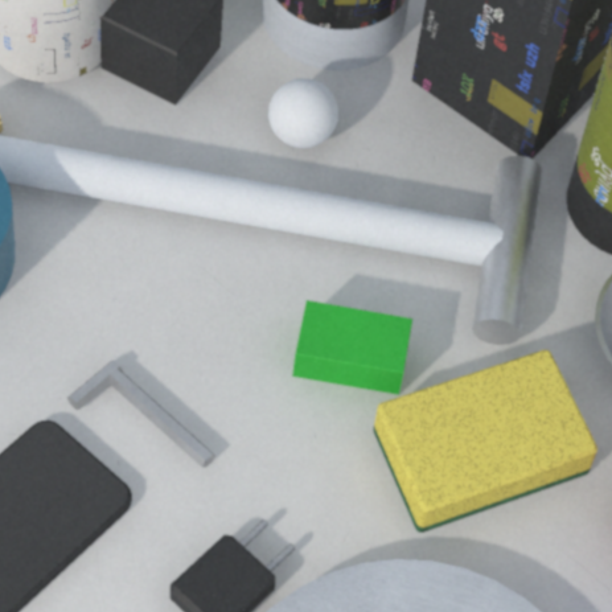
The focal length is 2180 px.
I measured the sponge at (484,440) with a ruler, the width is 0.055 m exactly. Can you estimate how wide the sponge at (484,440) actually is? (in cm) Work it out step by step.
Actual size = 5.5 cm (your figure)
So the width is 5.5 cm.
